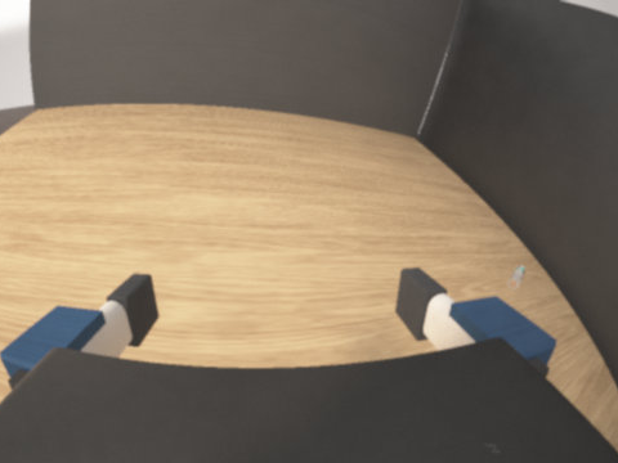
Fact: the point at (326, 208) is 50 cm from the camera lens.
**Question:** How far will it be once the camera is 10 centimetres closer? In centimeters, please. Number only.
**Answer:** 40

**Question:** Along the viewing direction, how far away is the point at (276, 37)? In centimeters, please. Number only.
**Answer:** 73.5

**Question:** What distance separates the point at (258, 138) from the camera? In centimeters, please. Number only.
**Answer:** 68.2

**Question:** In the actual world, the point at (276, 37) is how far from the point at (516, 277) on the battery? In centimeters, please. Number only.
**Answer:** 86.7

